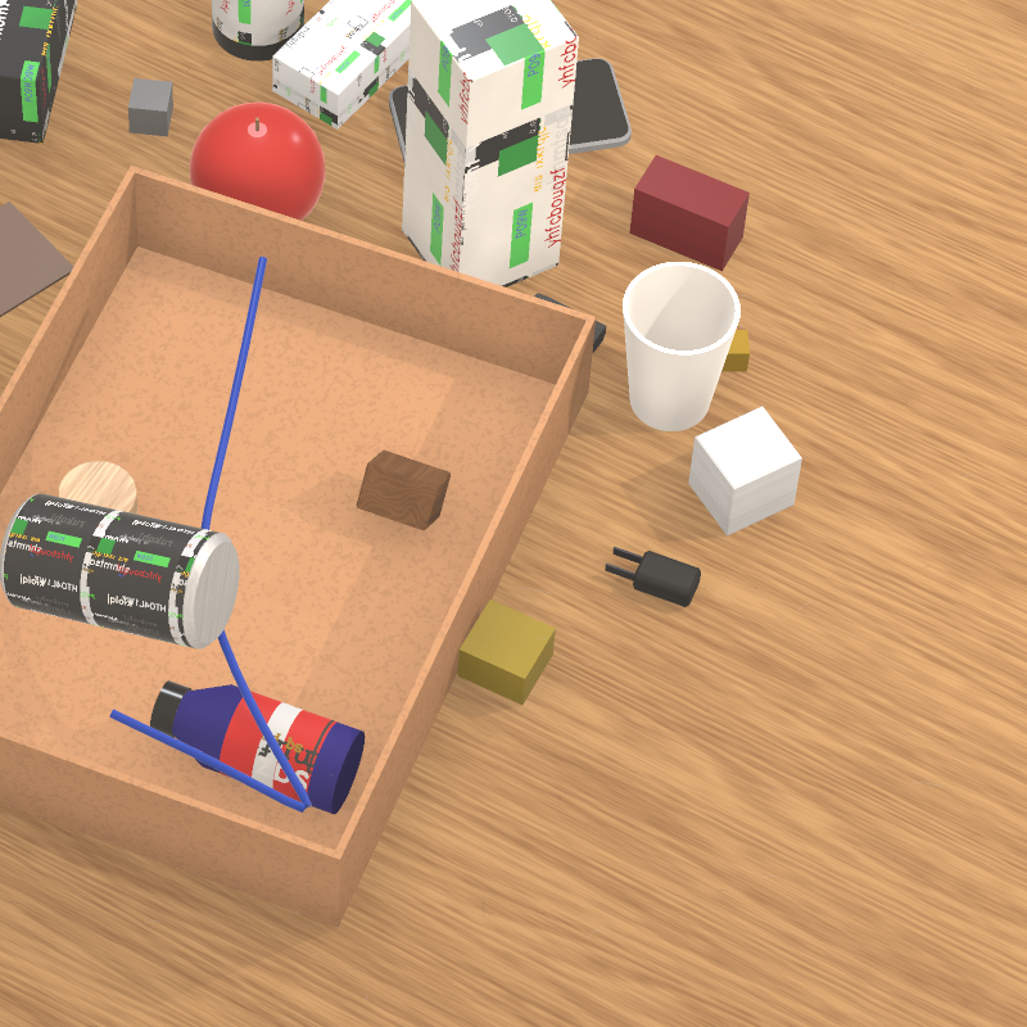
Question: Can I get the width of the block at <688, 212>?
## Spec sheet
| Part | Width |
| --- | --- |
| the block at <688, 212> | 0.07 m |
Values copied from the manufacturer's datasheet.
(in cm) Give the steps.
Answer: Real size = 7.0 cm (from the question)
Answer: 7.0 cm
